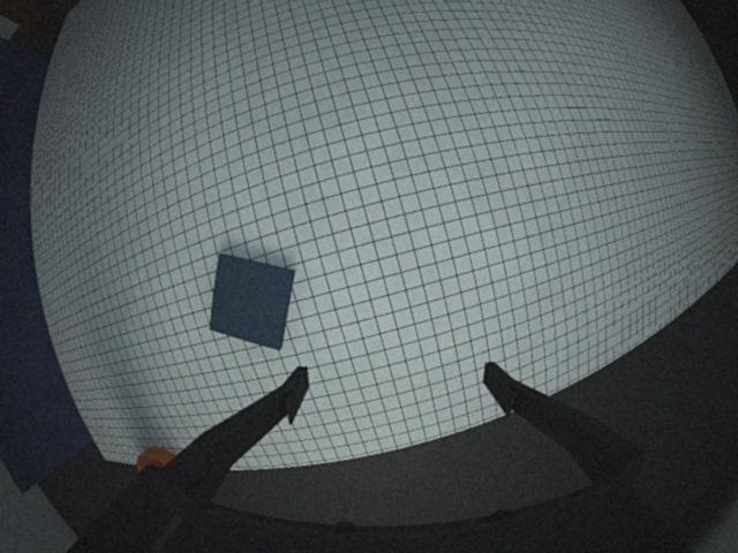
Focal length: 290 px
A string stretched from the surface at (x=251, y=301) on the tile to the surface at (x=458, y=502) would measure 133.6 cm.
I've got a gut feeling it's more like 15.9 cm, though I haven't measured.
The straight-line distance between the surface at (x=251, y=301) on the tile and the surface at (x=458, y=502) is 133.6 cm.
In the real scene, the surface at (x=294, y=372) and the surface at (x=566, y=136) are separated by 29.3 cm, point to point.
